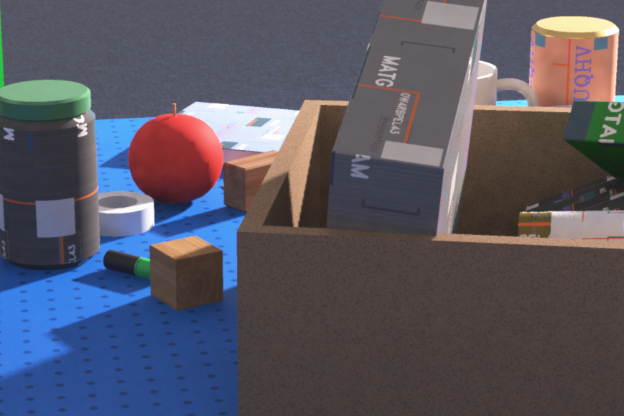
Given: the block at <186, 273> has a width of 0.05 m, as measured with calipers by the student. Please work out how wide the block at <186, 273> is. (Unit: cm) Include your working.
Actual span ≈ 5.0 cm, as given
No estimate is needed, so the answer is 5.0 cm.
